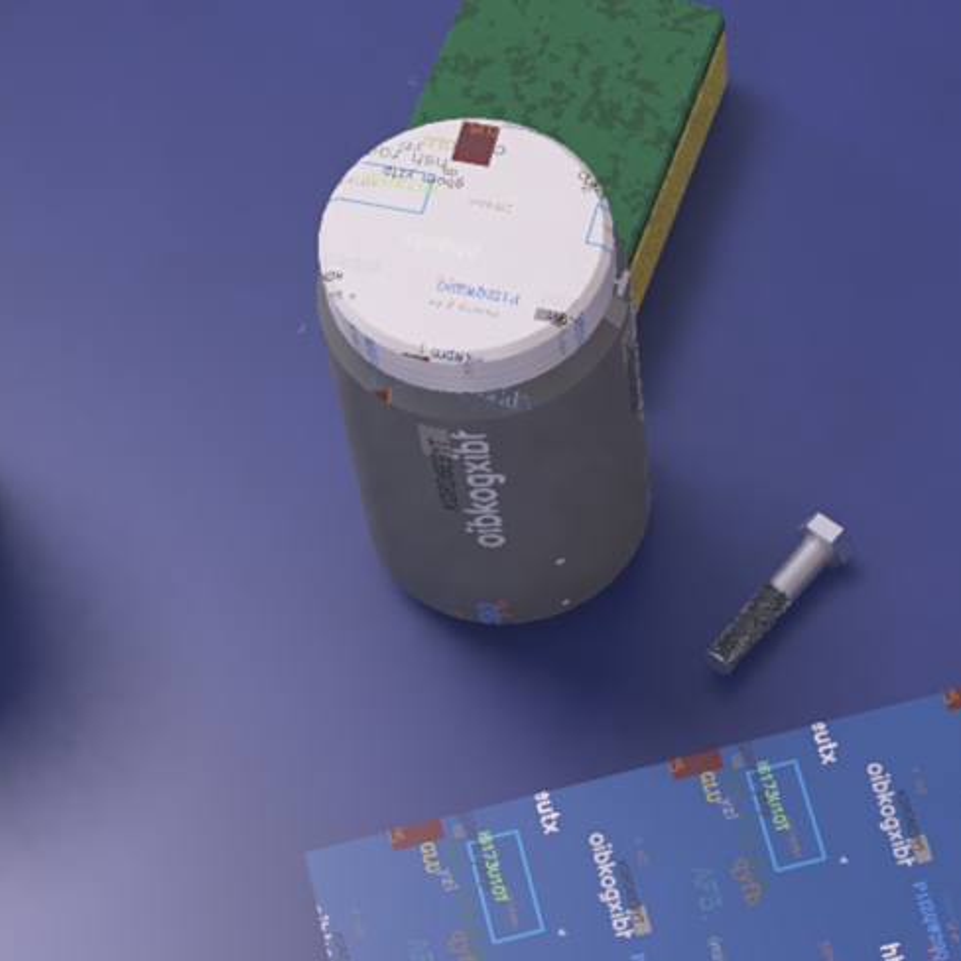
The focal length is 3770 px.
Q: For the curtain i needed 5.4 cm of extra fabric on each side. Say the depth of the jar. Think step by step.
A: True size ≈ 6.5 cm
Endpoints: (340, 400), (635, 341)
Size in pixels = sqrt((635 - 340)^2 + (400 - 341)^2) = 301 px
Distance = focal length * true size / size in pixels = 3770 * 6.5 / 301 = 81.4 cm
